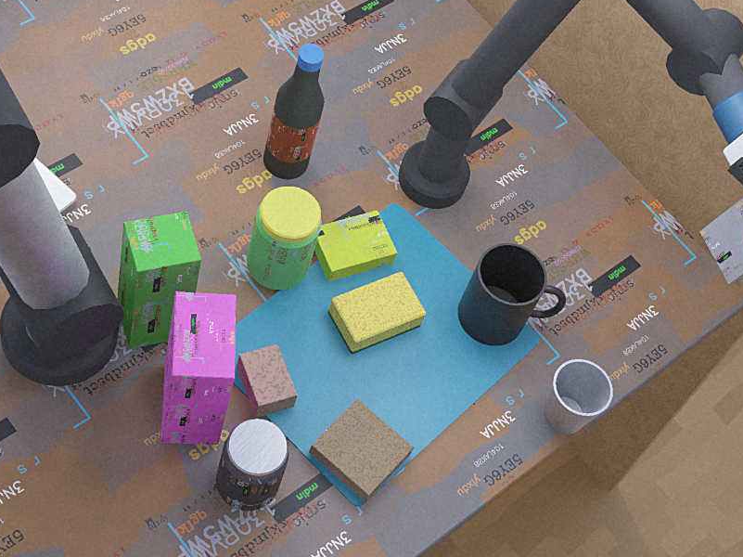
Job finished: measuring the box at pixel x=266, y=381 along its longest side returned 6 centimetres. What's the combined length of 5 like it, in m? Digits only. 0.3
